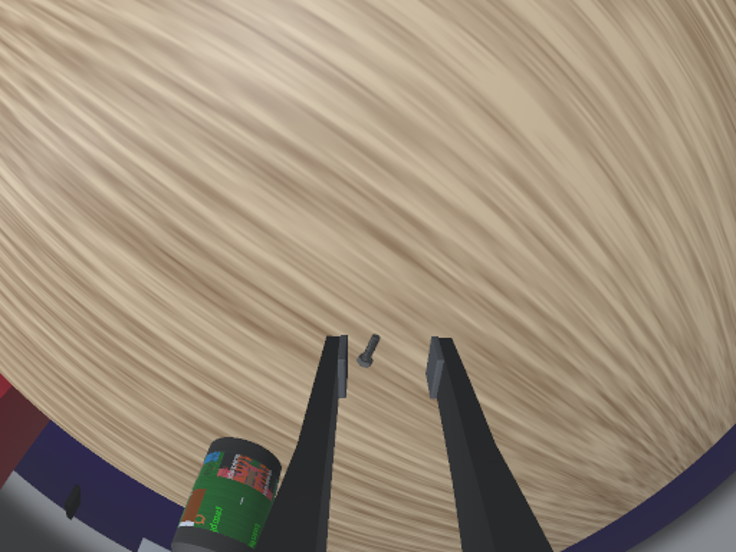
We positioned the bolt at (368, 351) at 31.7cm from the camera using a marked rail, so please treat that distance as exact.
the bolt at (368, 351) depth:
31.7cm
